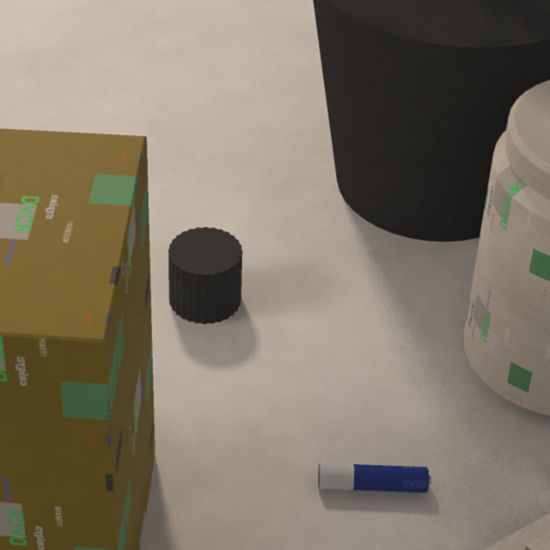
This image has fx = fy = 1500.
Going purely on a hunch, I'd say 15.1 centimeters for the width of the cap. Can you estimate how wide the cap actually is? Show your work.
Distance from the camera ≈ 67.9 cm
Edge pixels: (168, 275), (241, 275)
Apparent span = 241 - 168 = 73 px
Real span = distance from the camera * apparent span / focal length = 67.9 * 73 / 1500 = 3.3 cm
